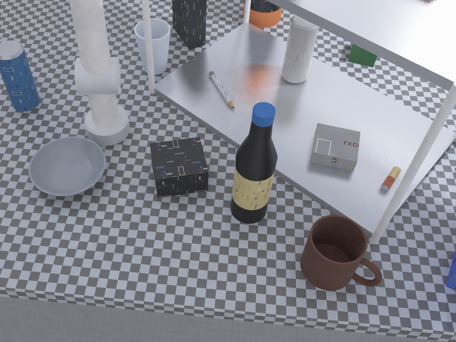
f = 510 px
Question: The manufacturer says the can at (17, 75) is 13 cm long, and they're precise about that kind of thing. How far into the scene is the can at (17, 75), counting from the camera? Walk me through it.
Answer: Physical size = 13.0 cm (from the question)
Edges: (5, 41), (28, 110)
Size in the image = √((28 − 5)² + (110 − 41)²) = 73 px
Distance = focal length × physical size ÷ size in the image = 510 × 13.0 ÷ 73 = 90.8 cm
